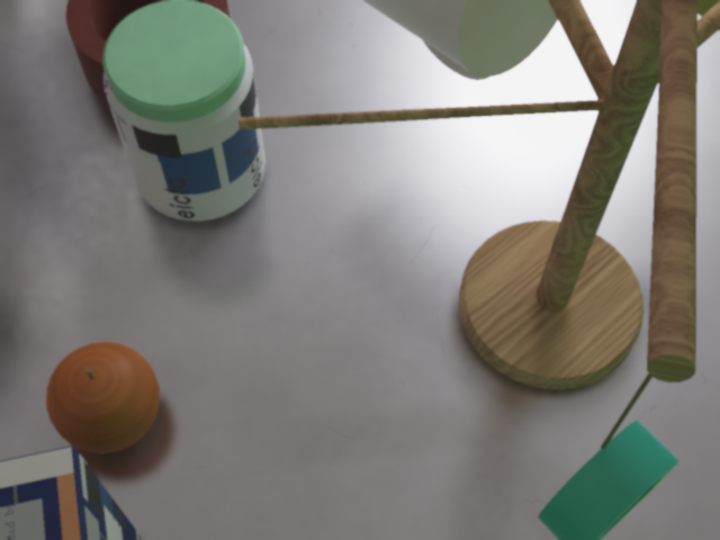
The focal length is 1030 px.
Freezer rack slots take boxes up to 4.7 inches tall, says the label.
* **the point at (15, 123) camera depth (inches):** 27.7
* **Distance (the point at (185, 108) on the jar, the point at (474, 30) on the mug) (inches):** 6.4
